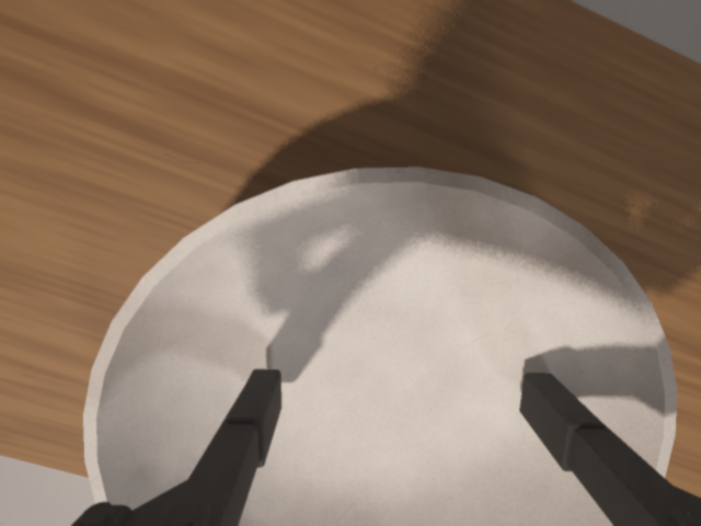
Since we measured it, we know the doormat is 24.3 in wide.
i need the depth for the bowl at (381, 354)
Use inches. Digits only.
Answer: 4.7
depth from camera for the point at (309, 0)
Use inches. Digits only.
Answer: 3.8
